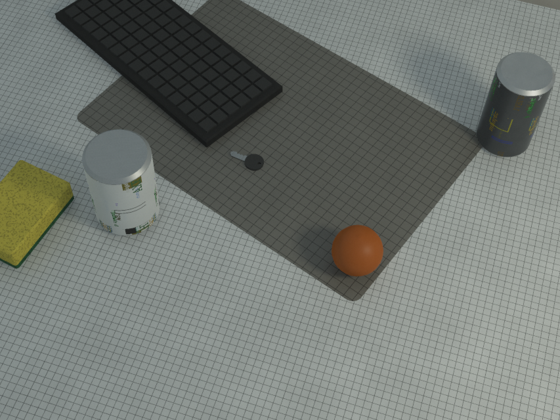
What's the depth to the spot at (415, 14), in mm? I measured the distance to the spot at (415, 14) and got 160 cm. 1600 mm
